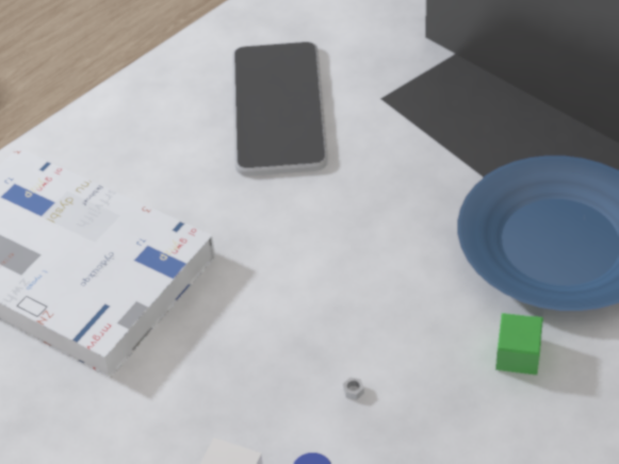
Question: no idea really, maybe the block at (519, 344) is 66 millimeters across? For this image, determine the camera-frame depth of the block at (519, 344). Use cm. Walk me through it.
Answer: True size ≈ 2.8 cm
Edges: (497, 341), (540, 346)
Size in pixels = √((540 − 497)² + (346 − 341)²) = 43 px
Focal length ≈ 1330 px
Depth = focal length × true size ÷ size in pixels = 1330 × 2.8 ÷ 43 = 86.6 cm
